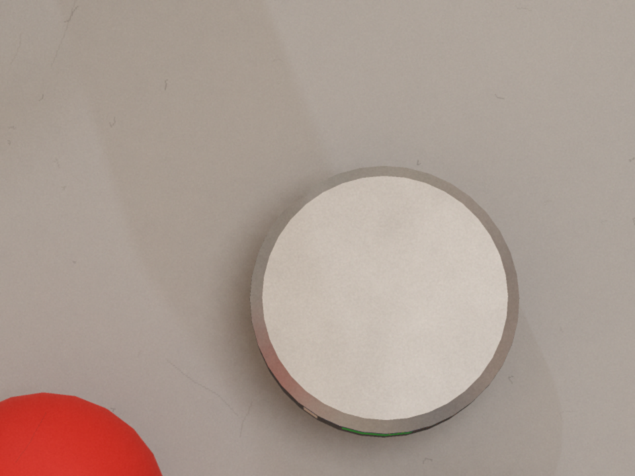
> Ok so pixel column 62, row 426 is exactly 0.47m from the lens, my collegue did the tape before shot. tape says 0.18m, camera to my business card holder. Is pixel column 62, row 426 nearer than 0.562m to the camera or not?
yes
